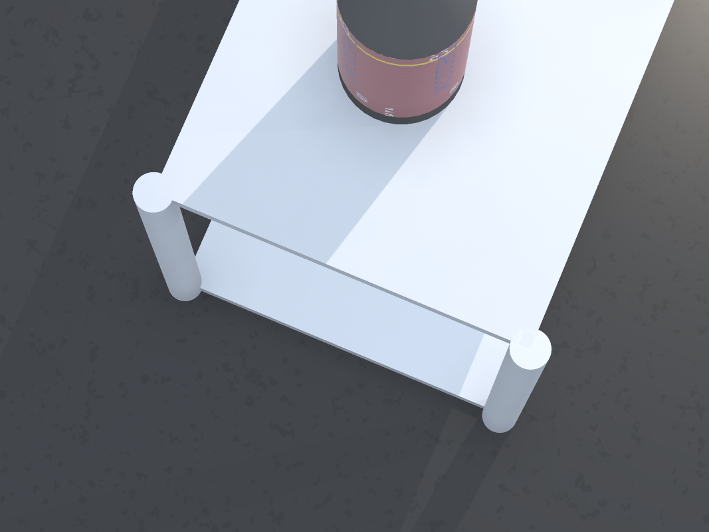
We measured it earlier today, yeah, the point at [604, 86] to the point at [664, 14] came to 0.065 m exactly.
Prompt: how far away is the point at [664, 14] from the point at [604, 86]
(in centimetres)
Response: 6.5 cm.

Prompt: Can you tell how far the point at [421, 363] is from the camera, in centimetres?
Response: Approx. 193.4 cm.

